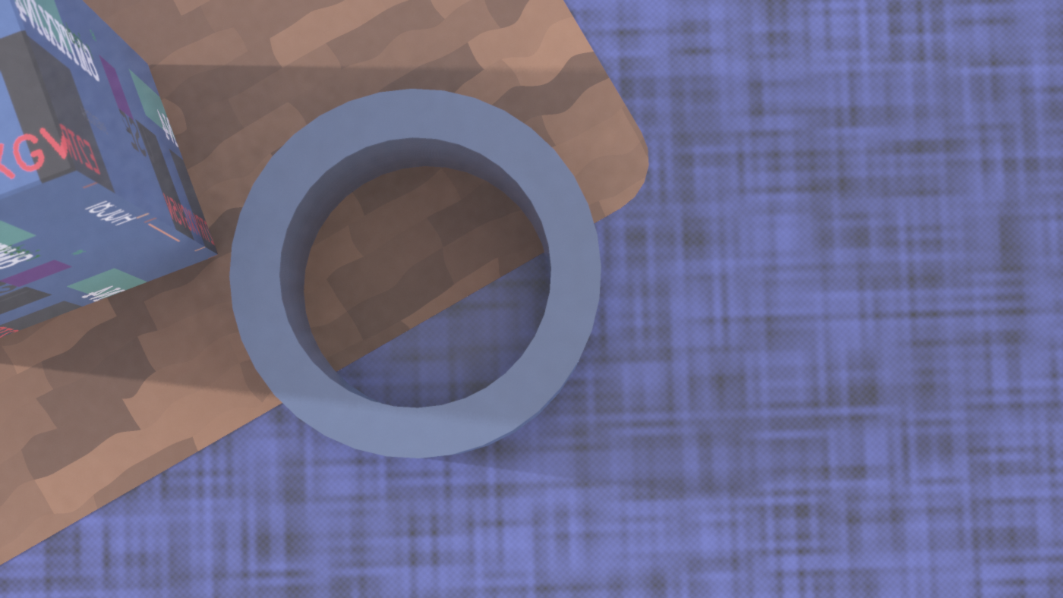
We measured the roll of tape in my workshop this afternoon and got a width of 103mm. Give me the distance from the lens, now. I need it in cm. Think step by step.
Real size = 10.3 cm (as stated)
Edge pixels: (231, 262), (599, 285)
Apparent size = sqrt((599 - 231)^2 + (285 - 262)^2) = 369 px
Focal length: about 1660 px
Depth = focal length * real size / apparent size = 1660 * 10.3 / 369 = 46.3 cm
